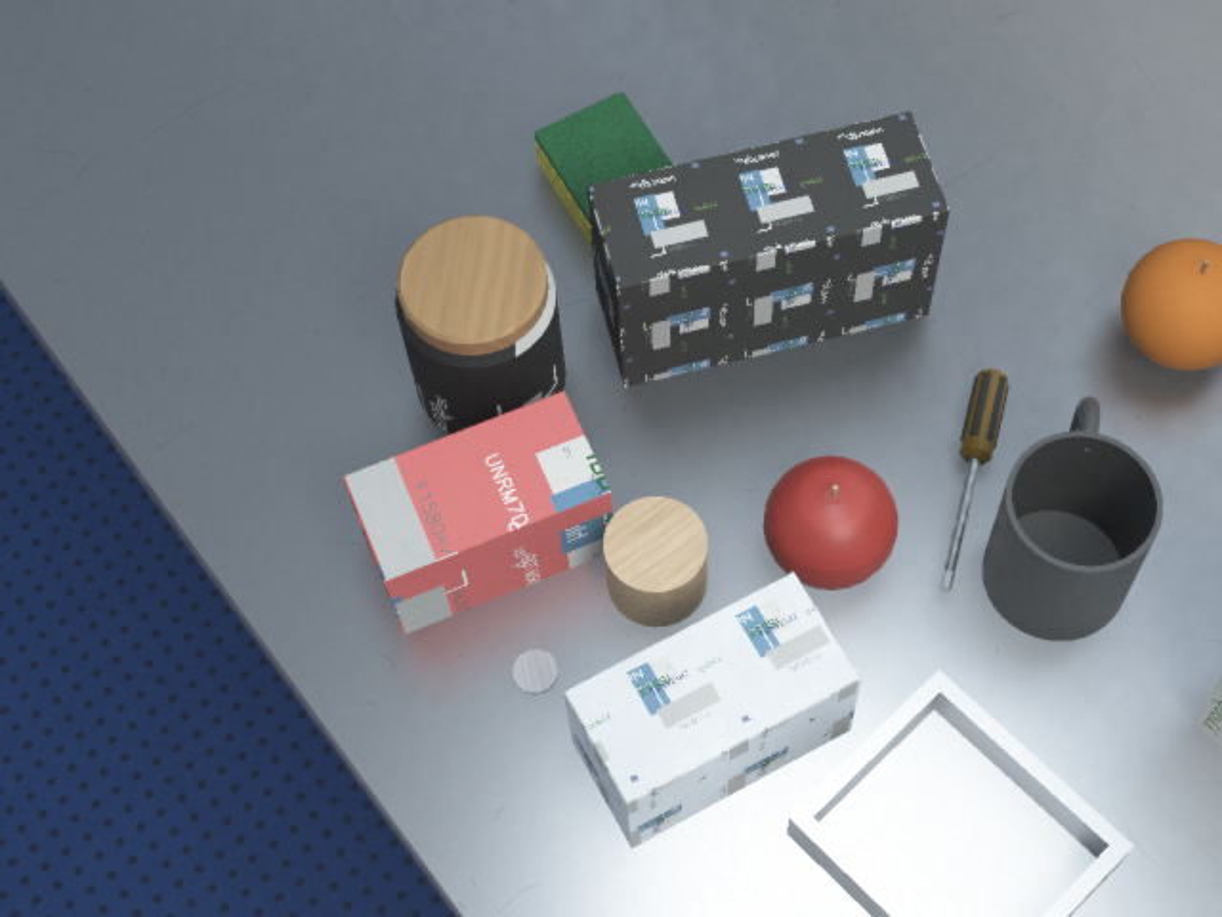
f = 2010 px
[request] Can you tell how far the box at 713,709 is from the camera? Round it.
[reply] Around 93 cm
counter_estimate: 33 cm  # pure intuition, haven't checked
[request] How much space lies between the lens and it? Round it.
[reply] Around 93 cm
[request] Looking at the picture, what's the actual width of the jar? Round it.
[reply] Around 8 cm
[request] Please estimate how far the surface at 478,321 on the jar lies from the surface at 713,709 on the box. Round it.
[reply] Around 22 cm
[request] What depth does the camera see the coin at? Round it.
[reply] Around 102 cm
